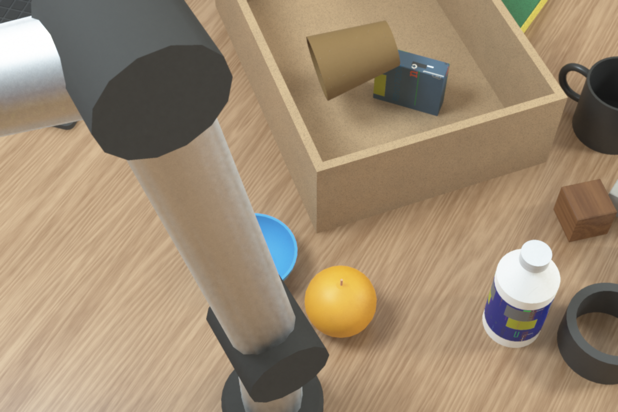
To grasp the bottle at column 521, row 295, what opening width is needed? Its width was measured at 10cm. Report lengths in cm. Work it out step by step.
Actual size = 10.0 cm (from the question)
So the width is 10.0 cm.
